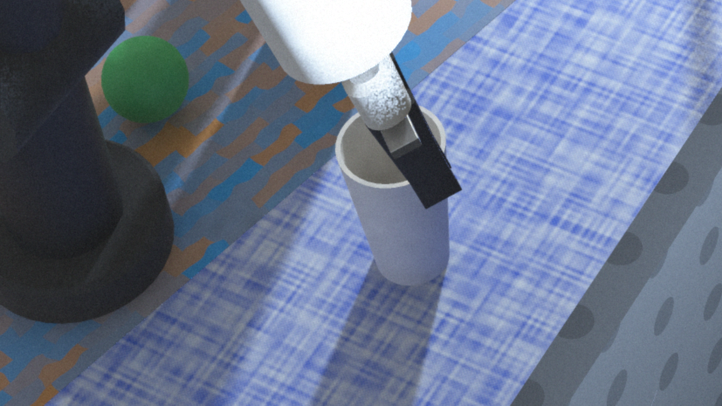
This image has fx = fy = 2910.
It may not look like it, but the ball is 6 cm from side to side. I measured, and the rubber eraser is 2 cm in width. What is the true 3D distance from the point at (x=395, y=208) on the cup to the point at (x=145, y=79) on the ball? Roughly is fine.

24 cm

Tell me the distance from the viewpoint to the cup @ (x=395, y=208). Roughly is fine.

184 cm

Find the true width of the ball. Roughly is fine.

6 cm

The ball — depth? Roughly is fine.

199 cm

